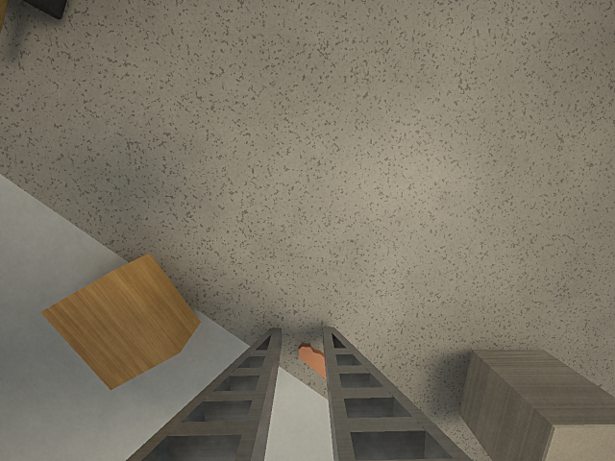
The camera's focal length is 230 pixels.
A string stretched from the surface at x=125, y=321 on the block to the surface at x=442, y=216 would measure 127mm.
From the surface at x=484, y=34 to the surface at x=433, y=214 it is 68mm.
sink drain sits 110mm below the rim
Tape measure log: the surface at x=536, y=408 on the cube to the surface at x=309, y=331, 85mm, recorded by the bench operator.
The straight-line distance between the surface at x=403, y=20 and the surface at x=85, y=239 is 147mm.
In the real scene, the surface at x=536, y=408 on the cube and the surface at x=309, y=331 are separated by 85mm, point to point.
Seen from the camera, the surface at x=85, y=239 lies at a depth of 94mm.
